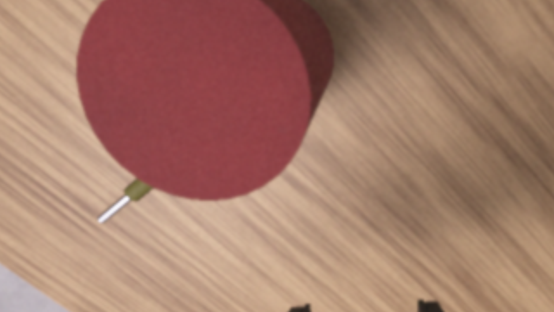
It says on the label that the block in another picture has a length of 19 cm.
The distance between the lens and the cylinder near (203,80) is 9.3 cm.
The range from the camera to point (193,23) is 9 cm.
